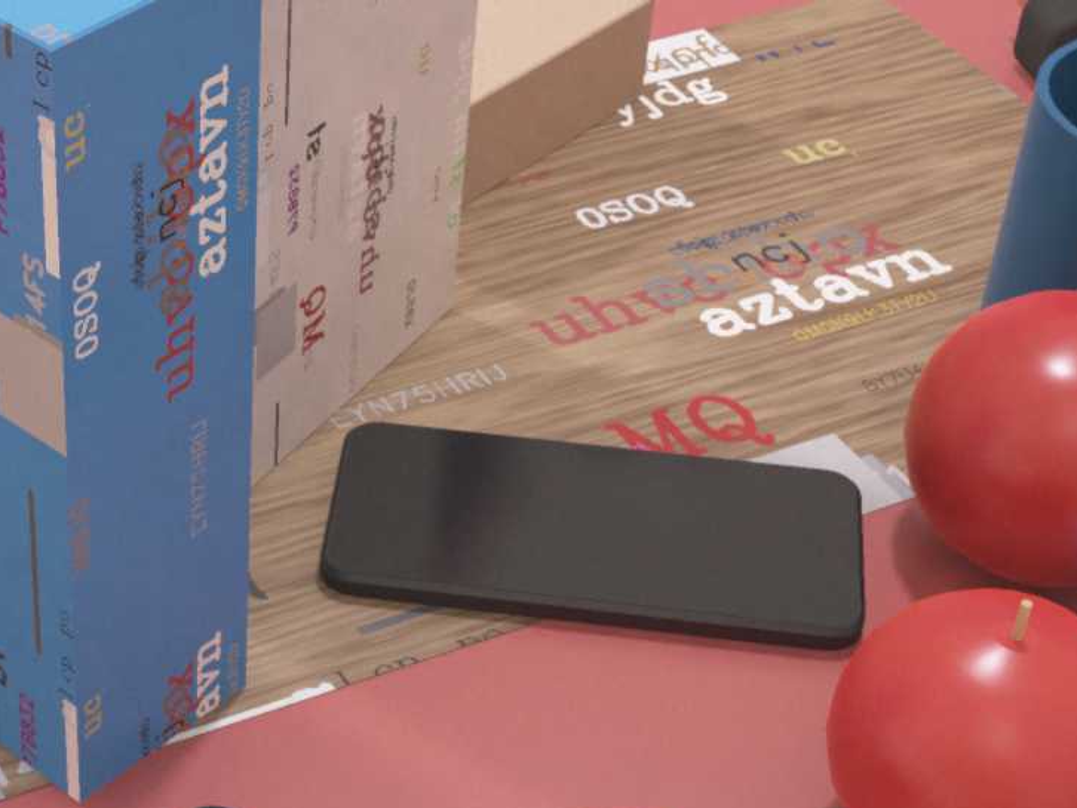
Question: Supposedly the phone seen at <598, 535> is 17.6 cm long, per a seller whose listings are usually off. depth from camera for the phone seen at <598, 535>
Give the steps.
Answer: Physical size ≈ 14.5 cm
Endpoints: (332, 505), (862, 564)
Size in the image = √((862 − 332)² + (564 − 505)²) = 533 px
Focal length ≈ 2590 px
Distance from the camera = focal length × physical size / size in the image = 2590 × 14.5 / 533 = 70.5 cm
